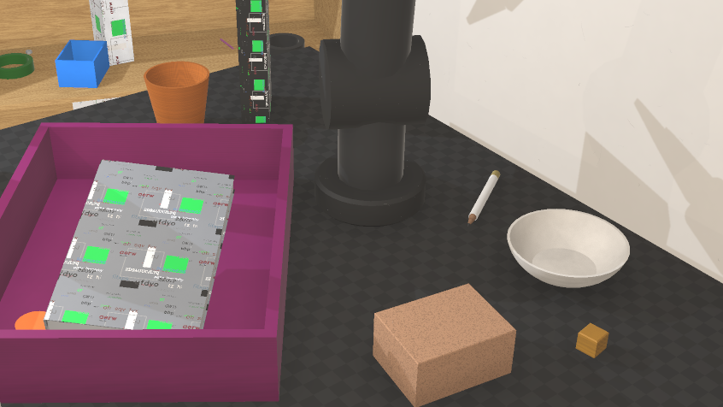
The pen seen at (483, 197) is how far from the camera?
1192 millimetres
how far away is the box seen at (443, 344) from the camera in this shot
894 millimetres
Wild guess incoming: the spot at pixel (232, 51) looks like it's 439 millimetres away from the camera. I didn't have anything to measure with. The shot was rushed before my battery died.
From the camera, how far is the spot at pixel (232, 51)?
2458 millimetres
